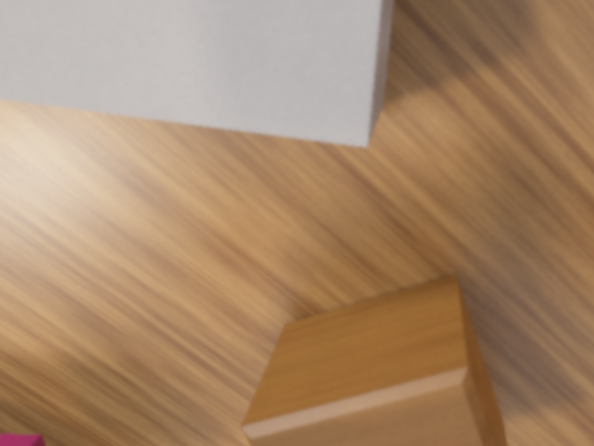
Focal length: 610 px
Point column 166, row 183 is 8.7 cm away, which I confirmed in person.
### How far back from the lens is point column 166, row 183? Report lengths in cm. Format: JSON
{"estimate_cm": 8.7}

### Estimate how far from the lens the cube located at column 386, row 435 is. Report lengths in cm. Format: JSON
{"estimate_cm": 6.3}

